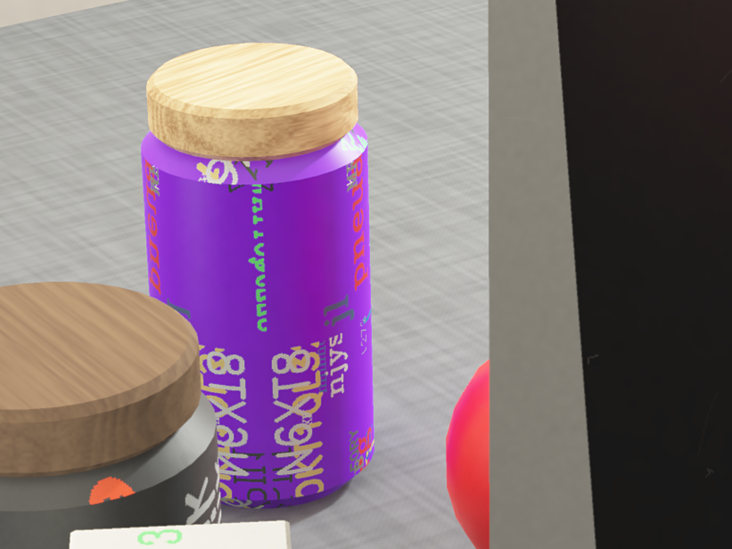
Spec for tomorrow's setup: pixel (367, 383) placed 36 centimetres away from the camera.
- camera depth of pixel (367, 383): 79.1 centimetres
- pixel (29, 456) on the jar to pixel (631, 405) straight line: 12.5 centimetres
